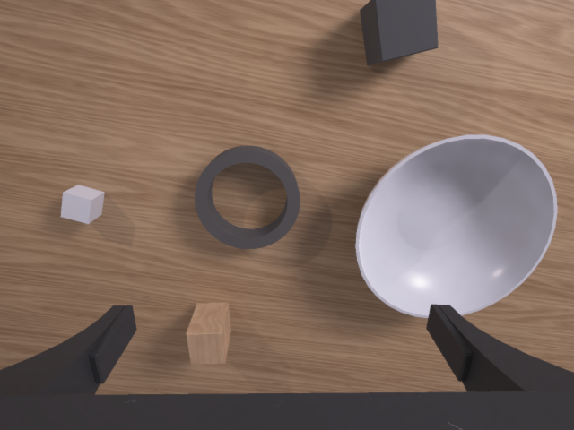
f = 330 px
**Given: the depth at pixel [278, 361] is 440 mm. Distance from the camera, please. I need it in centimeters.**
44 cm

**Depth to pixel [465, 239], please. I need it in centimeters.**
37.7 cm

